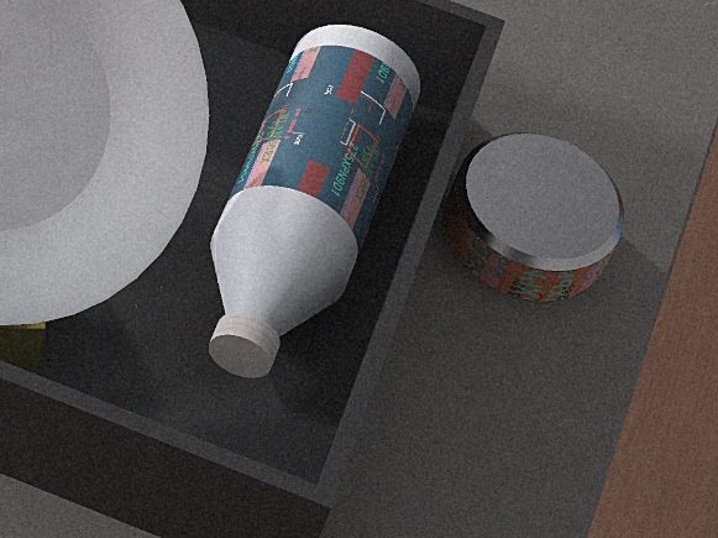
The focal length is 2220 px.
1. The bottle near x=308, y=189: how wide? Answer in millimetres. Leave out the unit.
65
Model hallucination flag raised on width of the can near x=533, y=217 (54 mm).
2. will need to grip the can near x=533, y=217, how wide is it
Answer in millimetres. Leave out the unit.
83
